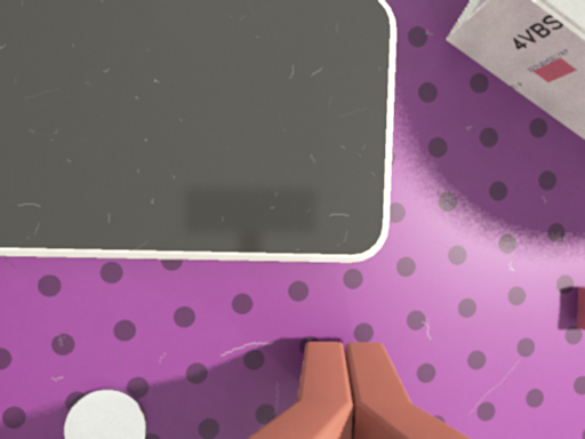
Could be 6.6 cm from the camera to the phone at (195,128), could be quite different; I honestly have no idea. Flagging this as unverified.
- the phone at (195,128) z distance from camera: 8.9 cm
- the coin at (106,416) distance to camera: 9.4 cm
